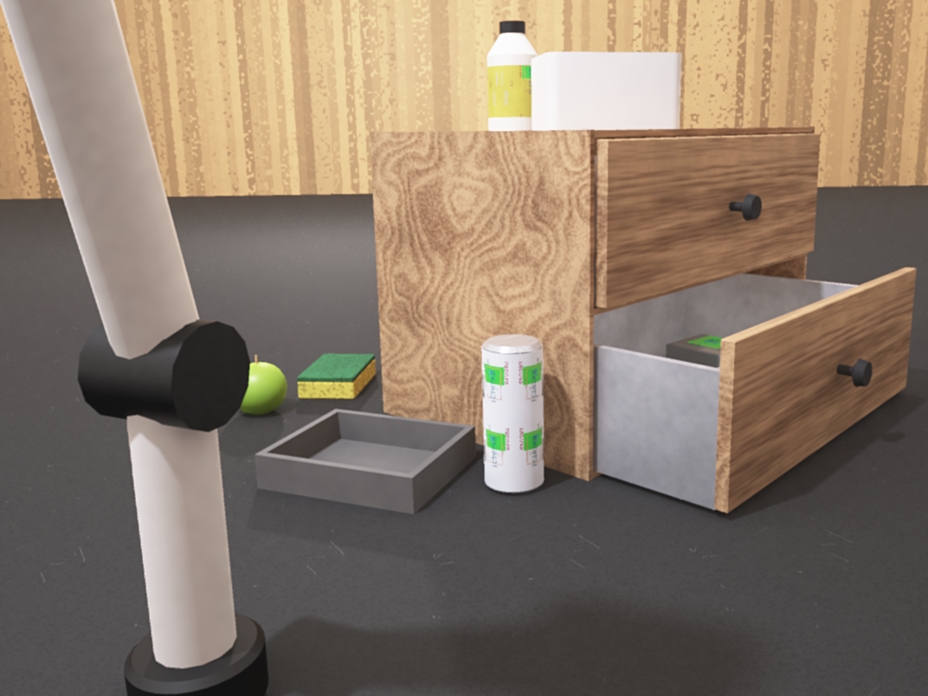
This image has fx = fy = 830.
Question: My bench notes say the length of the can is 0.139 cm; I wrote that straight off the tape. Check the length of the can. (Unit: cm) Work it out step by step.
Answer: 0.139 cm can't be right, so I'll go by the picture.
Depth ≈ 71.9 cm
Endpoints: (511, 334), (515, 494)
Apparent span = sqrt((515 - 511)^2 + (494 - 334)^2) = 160 px
Real span = depth * apparent span / focal length = 71.9 * 160 / 830 = 13.9 cm
